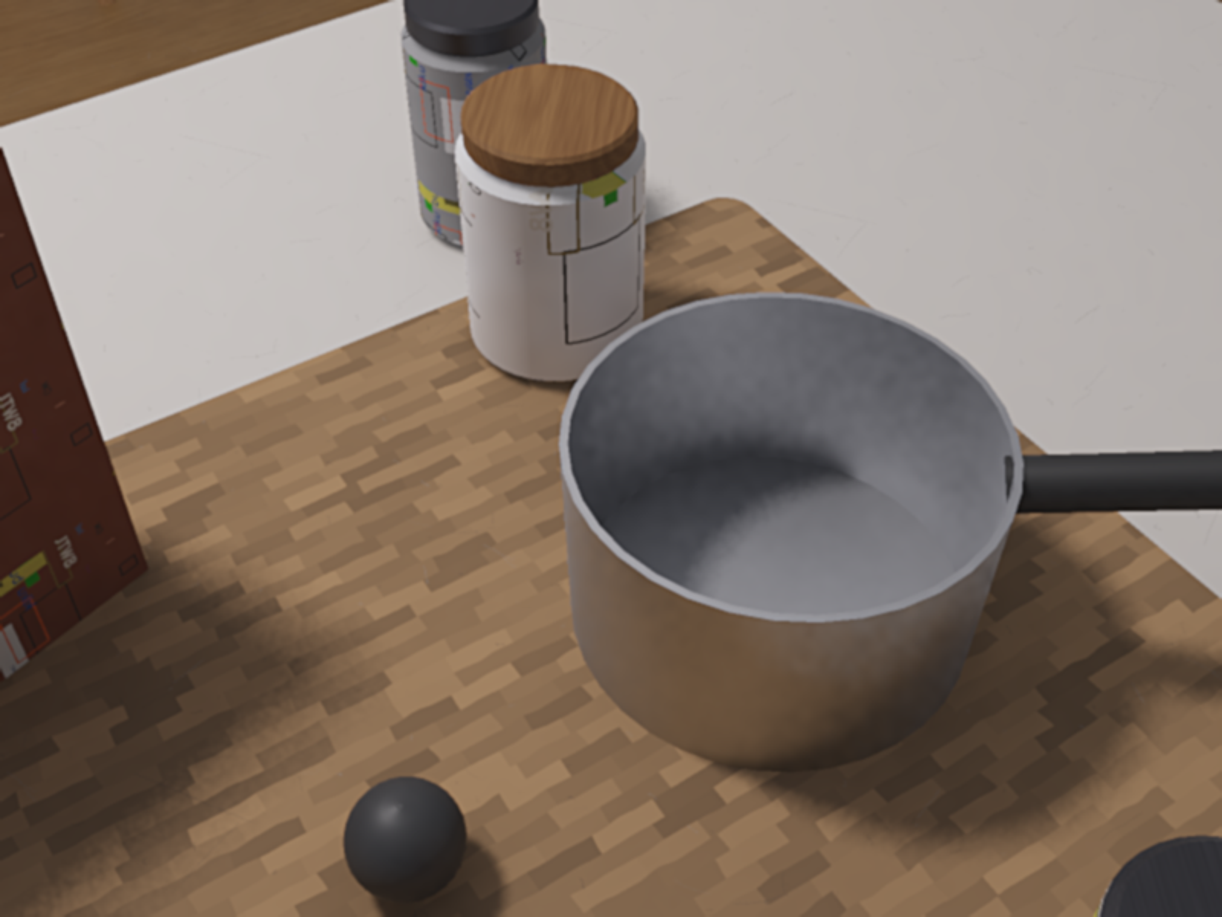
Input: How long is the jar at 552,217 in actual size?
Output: 14.3 centimeters
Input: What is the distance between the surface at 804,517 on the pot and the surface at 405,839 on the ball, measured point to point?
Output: 23.6 centimeters
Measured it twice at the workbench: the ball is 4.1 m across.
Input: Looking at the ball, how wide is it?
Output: Roughly 4.1 centimeters. The 4.1 m figure must have the wrong number or unit.
